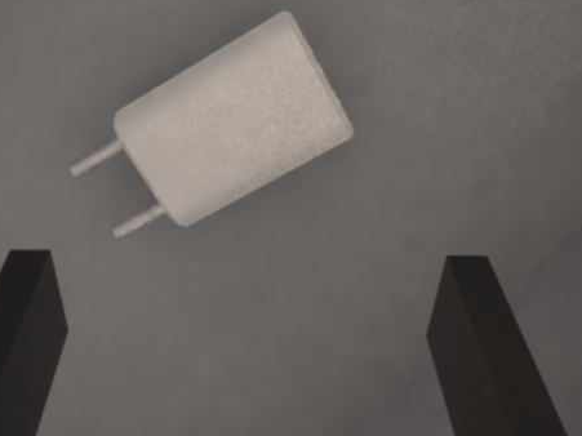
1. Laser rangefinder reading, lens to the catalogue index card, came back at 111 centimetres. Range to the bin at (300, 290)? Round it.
The depth of the bin at (300, 290) is 18 centimetres.
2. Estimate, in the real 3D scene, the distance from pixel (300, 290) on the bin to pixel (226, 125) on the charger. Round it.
From pixel (300, 290) on the bin to pixel (226, 125) on the charger it is 6 centimetres.
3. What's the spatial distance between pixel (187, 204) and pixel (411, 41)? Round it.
Measured in 3D, the distance from pixel (187, 204) to pixel (411, 41) is 7 centimetres.
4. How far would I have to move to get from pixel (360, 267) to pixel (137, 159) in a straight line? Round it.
Measured in 3D, the distance from pixel (360, 267) to pixel (137, 159) is 7 centimetres.
